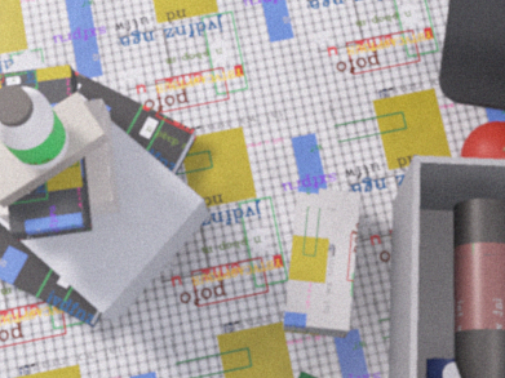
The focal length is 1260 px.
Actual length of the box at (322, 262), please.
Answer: 13.9 cm
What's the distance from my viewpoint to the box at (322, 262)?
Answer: 119.5 cm
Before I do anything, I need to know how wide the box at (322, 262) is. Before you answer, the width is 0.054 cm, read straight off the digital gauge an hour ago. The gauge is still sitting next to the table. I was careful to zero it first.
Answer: Roughly 6 cm. The 0.054 cm figure must have the wrong number or unit.
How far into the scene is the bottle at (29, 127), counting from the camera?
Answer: 96.6 cm
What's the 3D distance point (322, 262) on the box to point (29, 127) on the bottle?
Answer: 35.2 cm
